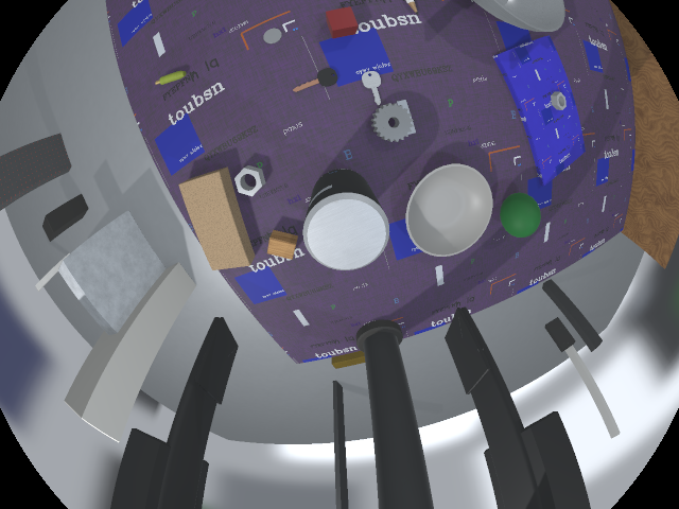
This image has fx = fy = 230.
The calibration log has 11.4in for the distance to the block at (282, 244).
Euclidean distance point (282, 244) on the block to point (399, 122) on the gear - 8in
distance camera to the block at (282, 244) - 11.4in
